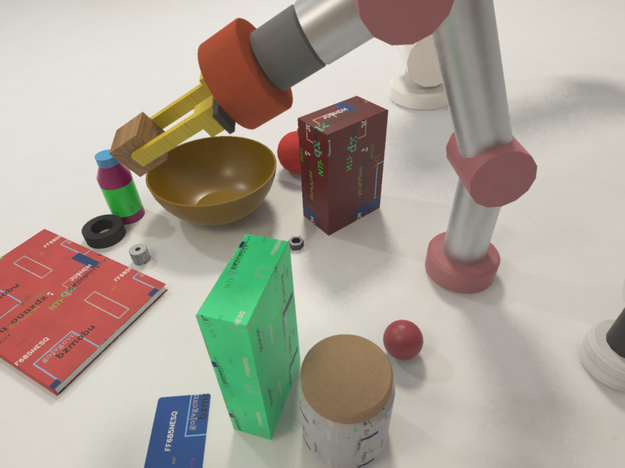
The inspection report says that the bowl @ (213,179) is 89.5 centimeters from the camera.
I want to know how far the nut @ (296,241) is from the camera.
76.3 centimeters
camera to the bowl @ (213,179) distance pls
89.5 centimeters
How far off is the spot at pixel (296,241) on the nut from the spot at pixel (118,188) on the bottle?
33.1 centimeters
